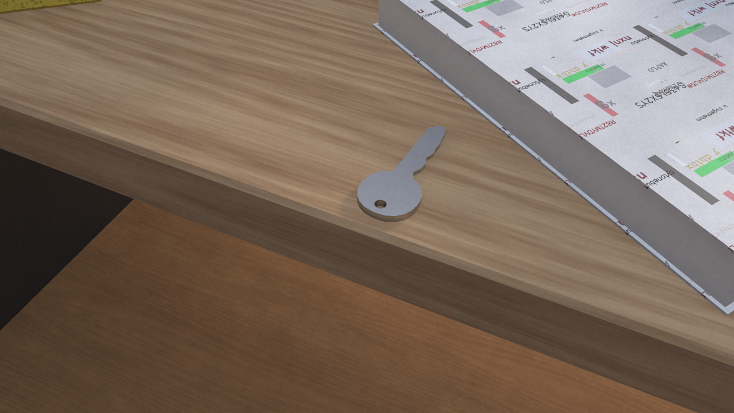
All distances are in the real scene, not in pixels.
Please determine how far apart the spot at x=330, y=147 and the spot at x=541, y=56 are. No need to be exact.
~0.08 m.
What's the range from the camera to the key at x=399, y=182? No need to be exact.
~0.23 m.
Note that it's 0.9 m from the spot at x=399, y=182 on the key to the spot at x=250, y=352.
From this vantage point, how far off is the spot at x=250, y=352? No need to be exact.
~1.08 m.
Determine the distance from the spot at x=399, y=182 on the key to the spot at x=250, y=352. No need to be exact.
0.9 m.
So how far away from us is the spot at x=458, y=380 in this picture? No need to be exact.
~1.05 m.
